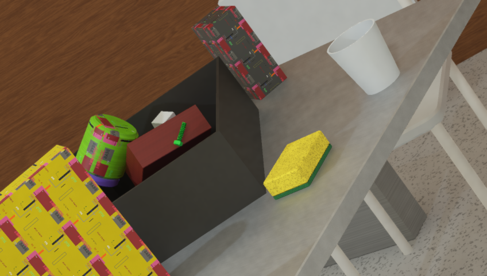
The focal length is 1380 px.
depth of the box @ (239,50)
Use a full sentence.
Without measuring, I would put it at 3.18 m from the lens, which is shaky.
The distance between the lens and the box @ (239,50) is 2.43 m.
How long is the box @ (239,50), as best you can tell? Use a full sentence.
The span of the box @ (239,50) along its longest direction is 0.18 m.
